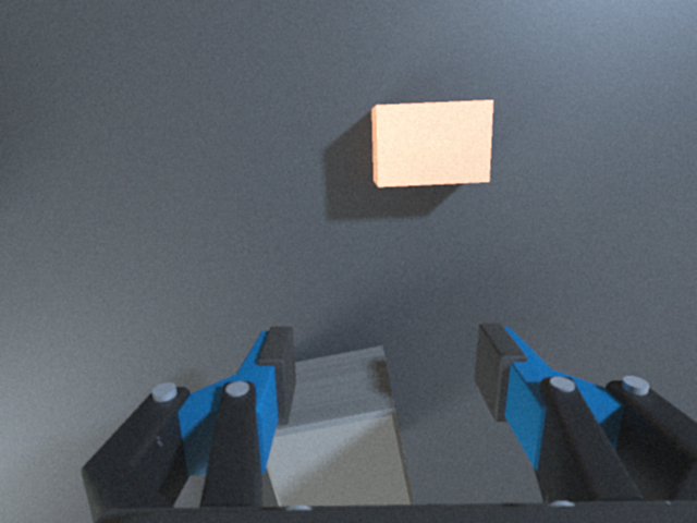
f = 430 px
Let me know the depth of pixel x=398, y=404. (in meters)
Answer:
0.176
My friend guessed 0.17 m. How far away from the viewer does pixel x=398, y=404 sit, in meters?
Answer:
0.176
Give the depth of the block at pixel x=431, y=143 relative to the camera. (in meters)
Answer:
0.129
